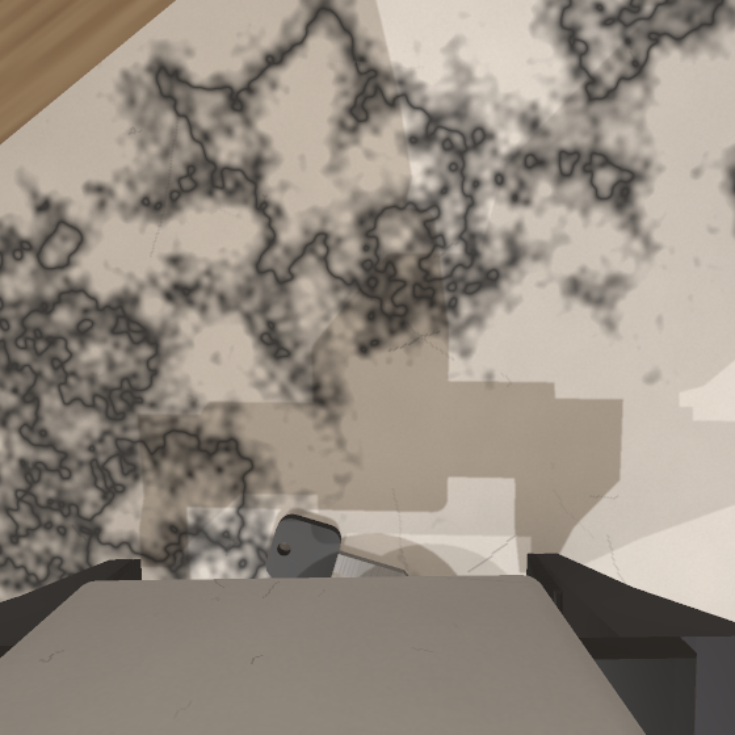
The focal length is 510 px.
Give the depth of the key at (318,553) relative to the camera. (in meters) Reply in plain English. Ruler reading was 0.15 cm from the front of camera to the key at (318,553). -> That 0.15 cm doesn't fit this picture. I'd estimate 0.147m.
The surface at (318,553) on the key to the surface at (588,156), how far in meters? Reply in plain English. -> Somewhere around 0.132m.
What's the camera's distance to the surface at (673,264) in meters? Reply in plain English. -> Around 0.139m.
